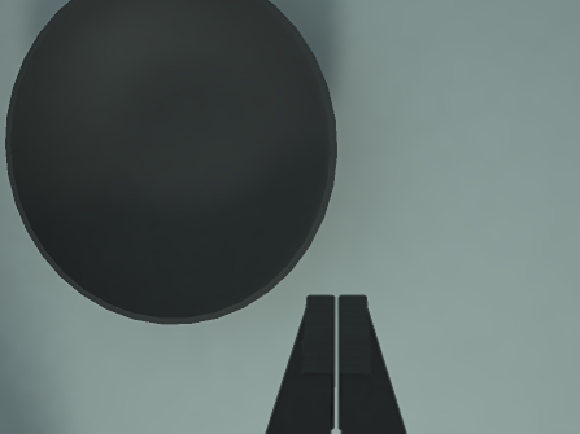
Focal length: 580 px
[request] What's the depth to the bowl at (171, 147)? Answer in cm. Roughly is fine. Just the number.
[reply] 31
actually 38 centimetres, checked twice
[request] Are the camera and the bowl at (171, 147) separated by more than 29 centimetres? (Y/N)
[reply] Y
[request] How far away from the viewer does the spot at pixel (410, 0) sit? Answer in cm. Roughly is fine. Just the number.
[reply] 34
